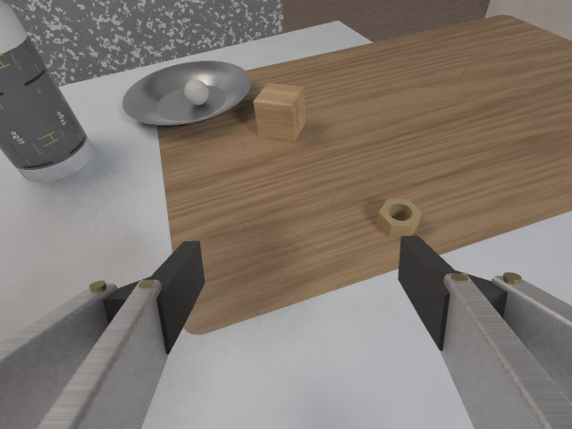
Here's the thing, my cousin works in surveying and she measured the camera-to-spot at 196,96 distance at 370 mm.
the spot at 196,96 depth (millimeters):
370
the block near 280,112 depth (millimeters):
313
